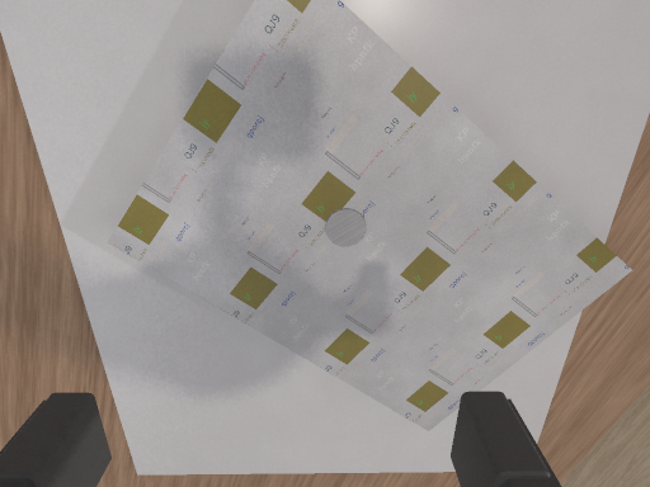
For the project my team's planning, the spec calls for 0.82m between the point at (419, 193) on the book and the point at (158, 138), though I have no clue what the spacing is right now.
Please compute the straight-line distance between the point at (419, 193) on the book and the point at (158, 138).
0.127m
